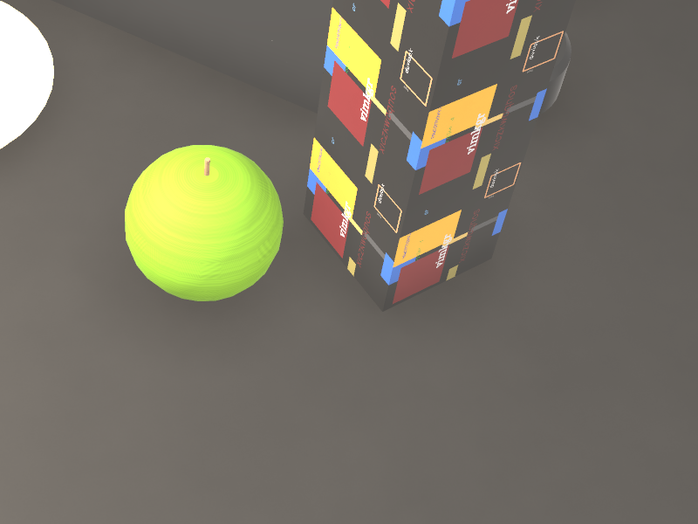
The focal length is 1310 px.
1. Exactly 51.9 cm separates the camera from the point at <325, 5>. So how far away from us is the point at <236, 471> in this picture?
45.2 cm
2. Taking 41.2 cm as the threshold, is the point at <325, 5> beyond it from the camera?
yes
